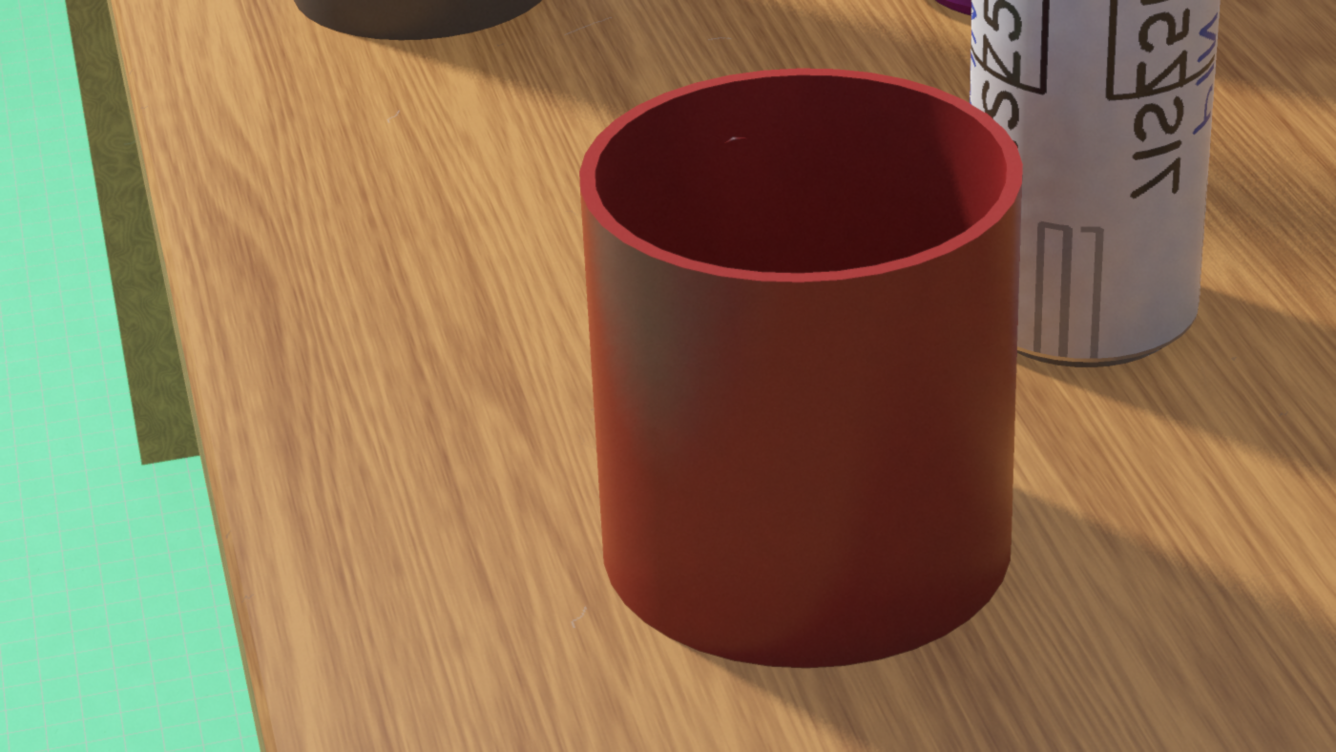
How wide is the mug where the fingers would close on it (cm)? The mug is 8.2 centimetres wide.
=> 8.2 centimetres
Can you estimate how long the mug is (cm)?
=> 12.1 centimetres
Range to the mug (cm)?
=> 53.8 centimetres
